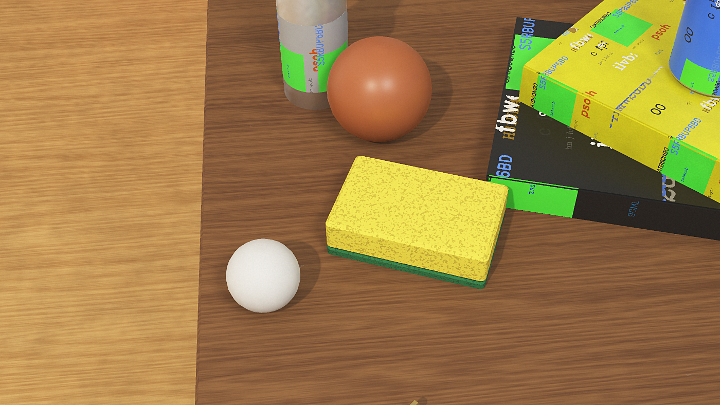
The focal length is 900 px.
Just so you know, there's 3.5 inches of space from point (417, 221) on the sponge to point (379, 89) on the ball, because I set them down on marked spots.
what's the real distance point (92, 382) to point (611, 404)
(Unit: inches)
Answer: 44.1 inches
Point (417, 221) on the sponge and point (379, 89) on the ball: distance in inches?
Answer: 3.5 inches
